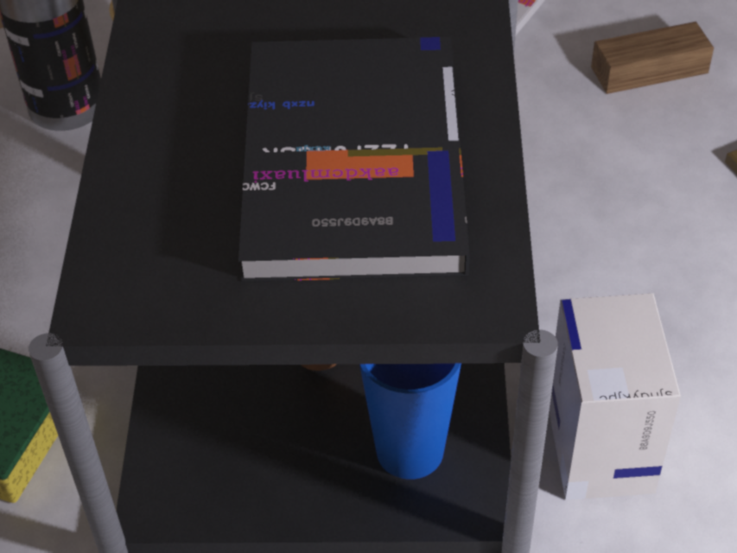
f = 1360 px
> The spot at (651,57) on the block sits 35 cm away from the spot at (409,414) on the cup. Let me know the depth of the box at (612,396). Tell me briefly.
That's 61 cm.
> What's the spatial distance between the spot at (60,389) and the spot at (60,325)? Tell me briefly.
It comes to 2.6 cm.
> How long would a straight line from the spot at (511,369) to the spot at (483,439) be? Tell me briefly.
I get 5.8 cm.
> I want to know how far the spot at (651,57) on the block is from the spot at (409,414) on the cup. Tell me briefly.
35 cm
